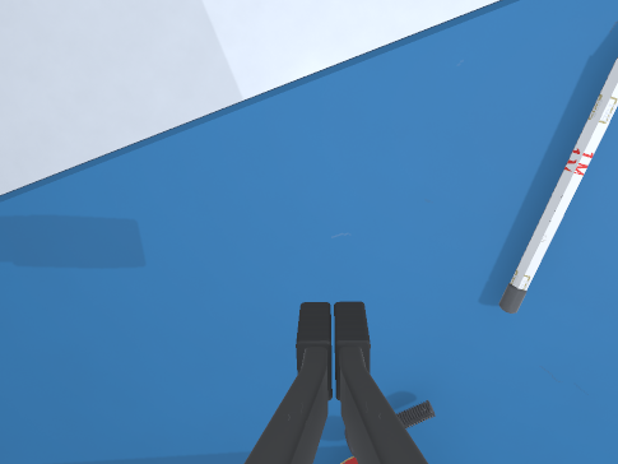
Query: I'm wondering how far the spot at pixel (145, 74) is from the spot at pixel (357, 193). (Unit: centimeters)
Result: Roughly 81.5 cm
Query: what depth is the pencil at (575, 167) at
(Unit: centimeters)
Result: Roughly 15.8 cm
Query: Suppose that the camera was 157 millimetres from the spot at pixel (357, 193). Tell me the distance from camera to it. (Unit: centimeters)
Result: 15.7 cm
